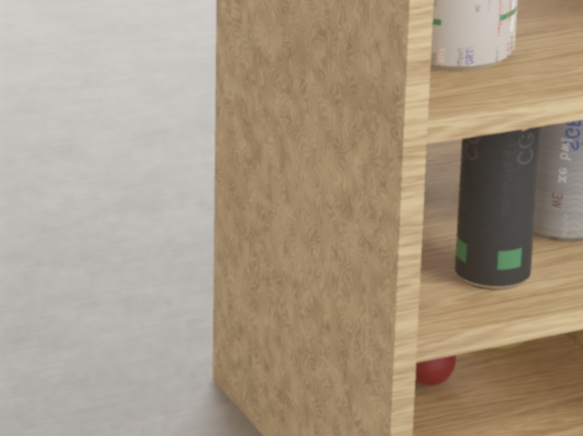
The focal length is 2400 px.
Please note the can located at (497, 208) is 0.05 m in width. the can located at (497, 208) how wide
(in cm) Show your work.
Physical span = 5.0 cm (from the question)
Answer: 5.0 cm
